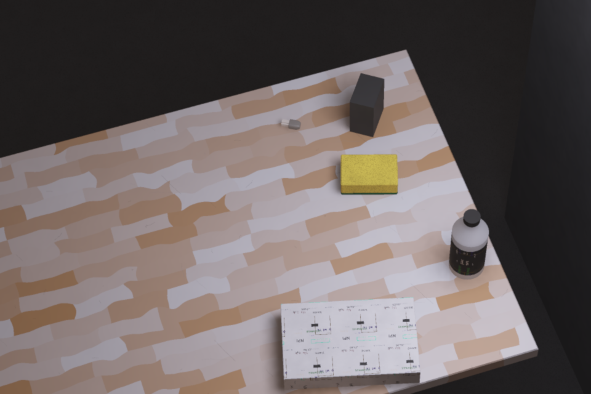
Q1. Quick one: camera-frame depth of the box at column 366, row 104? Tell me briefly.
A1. I'd estimate 3.11 metres.

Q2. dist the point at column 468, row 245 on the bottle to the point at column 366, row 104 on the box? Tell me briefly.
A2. It comes to 0.37 metres.

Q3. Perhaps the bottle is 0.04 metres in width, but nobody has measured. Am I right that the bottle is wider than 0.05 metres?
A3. yes

